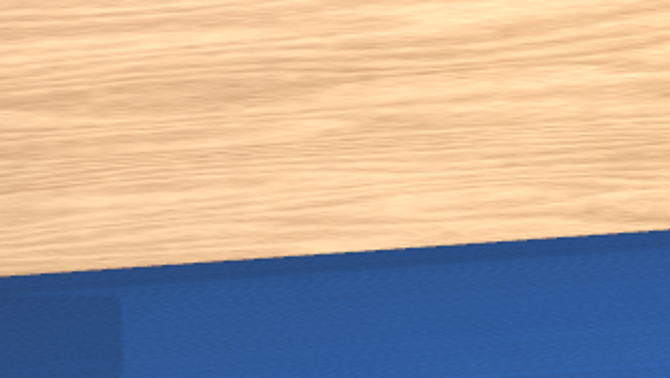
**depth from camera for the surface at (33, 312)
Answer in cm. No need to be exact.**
Looks like 88 cm.

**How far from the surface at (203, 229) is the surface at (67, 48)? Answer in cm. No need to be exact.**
Somewhere around 11 cm.

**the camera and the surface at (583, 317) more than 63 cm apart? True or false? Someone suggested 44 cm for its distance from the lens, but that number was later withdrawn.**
True.

